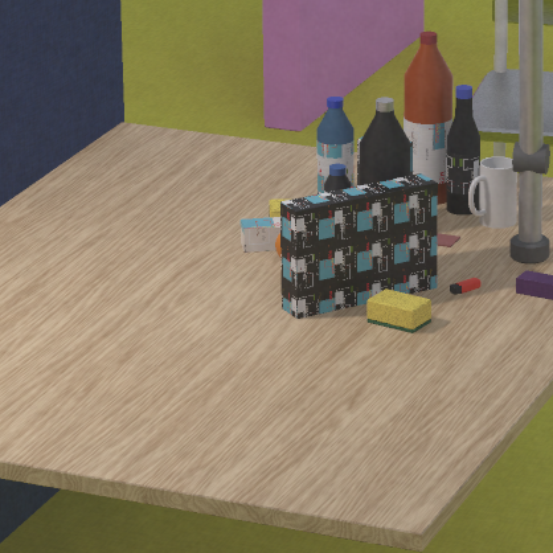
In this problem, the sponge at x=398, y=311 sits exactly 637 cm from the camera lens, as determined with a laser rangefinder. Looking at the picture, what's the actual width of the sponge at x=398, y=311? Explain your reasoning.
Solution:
Depth = 637.0 cm, as given
Edges: (394, 329), (403, 293)
Size in the image = sqrt((403 - 394)^2 + (329 - 293)^2) = 37 px
Focal length ≈ 3130 px
True size = depth * size in the image / focal length = 637.0 * 37 / 3130 = 7.5 cm
